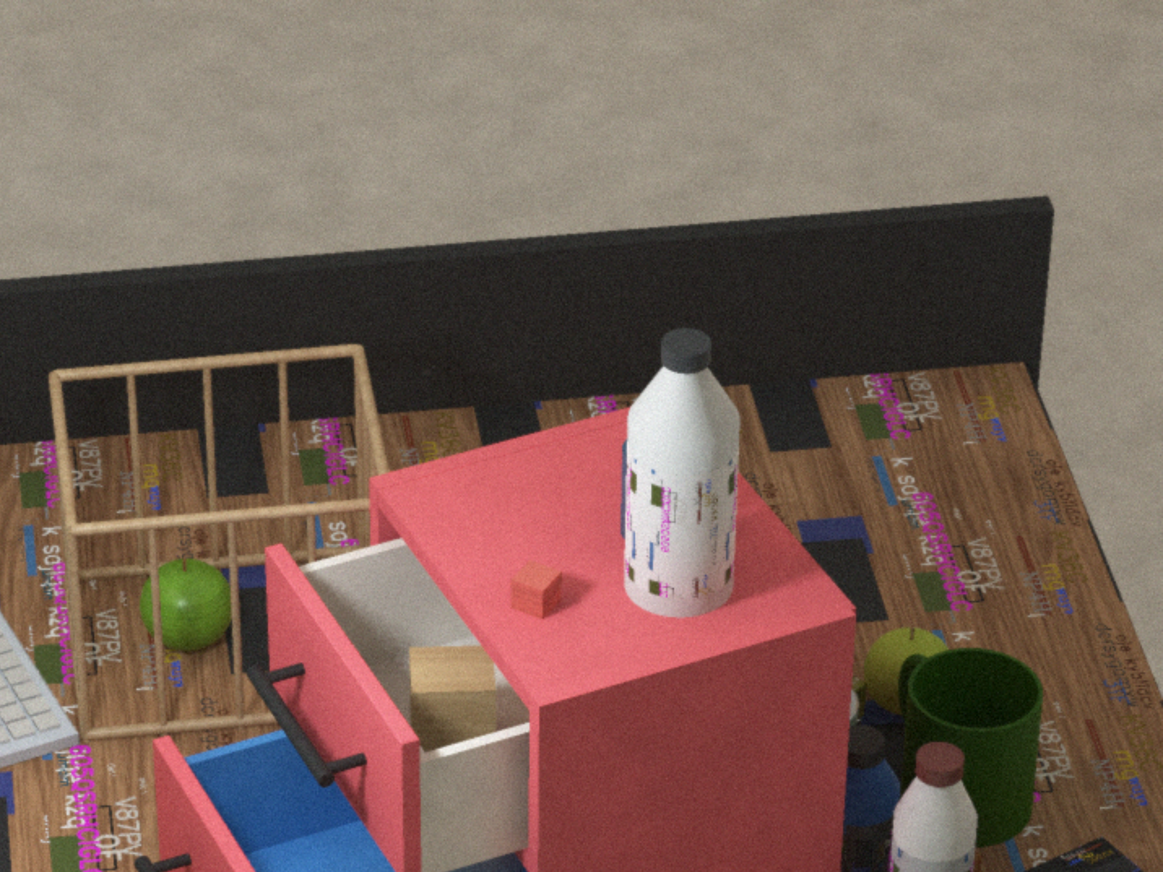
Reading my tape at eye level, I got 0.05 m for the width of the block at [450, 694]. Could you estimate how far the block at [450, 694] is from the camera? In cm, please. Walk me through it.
Actual size ≈ 5.0 cm (your figure)
Edge pixels: (411, 699), (494, 697)
Apparent size = √((494 − 411)² + (699 − 697)²) = 83 px
Focal length ≈ 4440 px
Depth = focal length × actual size ÷ apparent size = 4440 × 5.0 ÷ 83 = 267.5 cm
